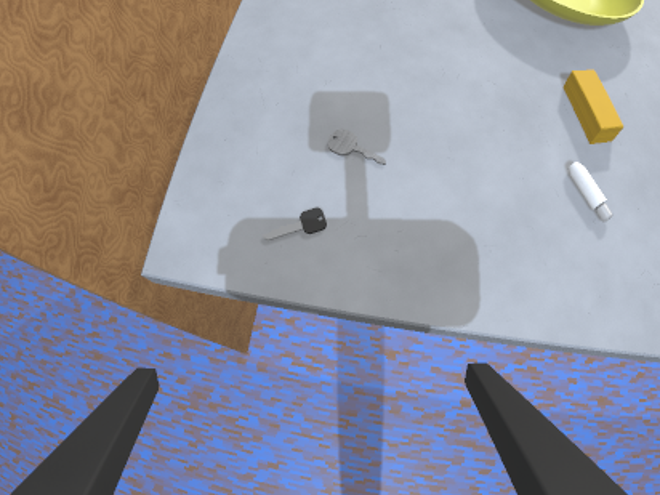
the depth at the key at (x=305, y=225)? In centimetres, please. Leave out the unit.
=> 34.6
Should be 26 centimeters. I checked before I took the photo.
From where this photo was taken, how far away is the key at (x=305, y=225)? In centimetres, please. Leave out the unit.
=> 26
